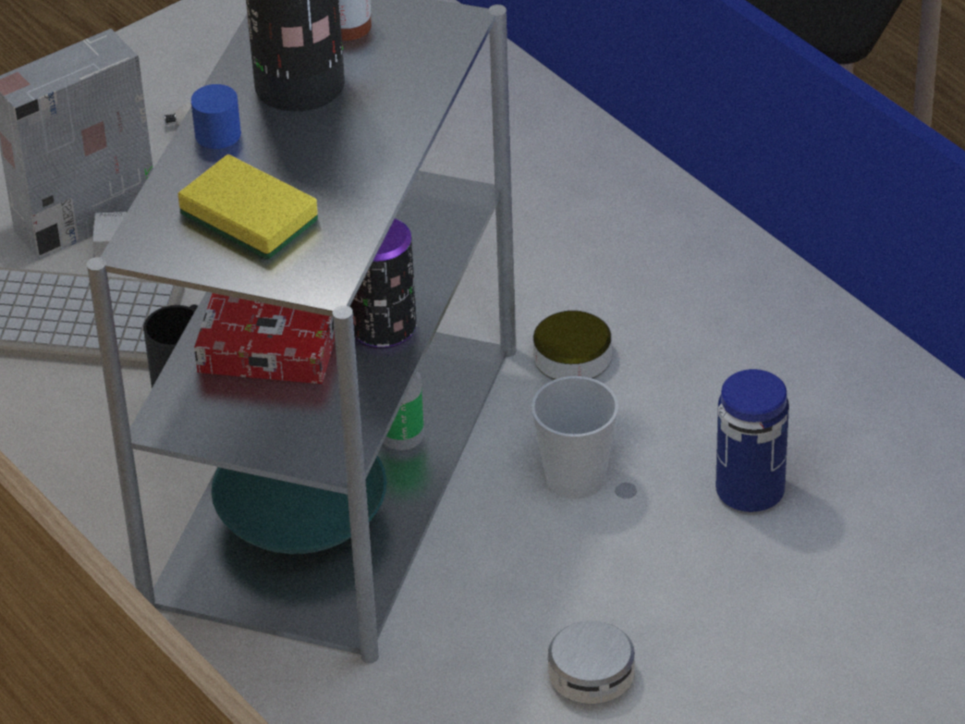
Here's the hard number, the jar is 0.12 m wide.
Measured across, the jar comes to 0.12 m.
